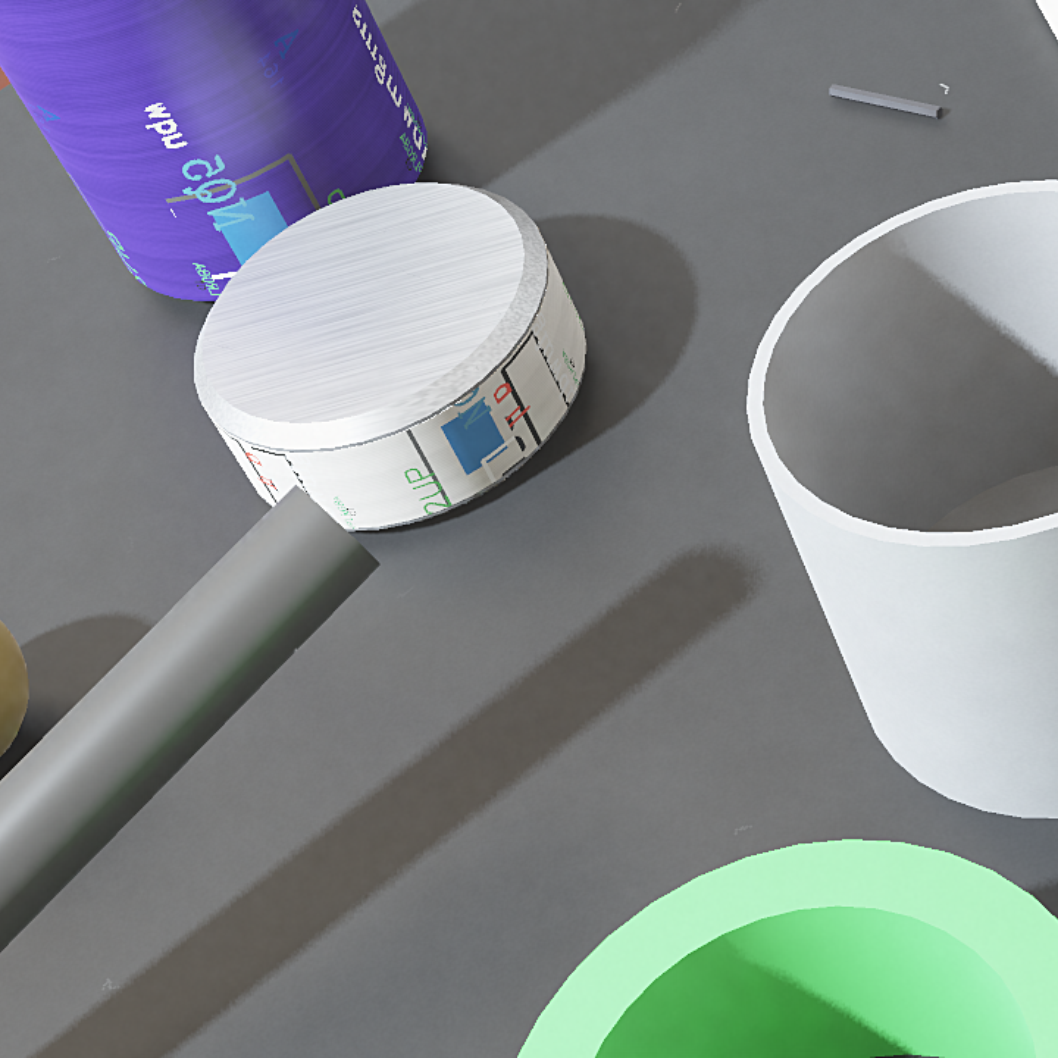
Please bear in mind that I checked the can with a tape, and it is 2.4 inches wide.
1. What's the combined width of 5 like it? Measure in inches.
12
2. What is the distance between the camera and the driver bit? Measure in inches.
18.9
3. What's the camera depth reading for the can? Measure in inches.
16.8
